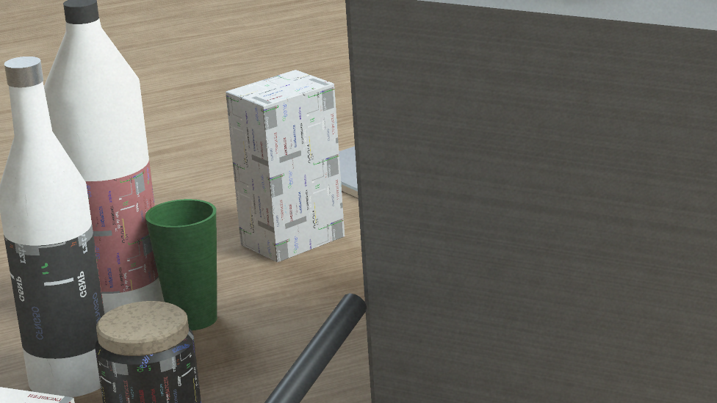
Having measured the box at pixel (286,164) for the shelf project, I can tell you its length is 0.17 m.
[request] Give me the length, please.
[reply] Using the given value, 0.17 m.
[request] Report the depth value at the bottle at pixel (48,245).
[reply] The camera is 1.39 m from the bottle at pixel (48,245).
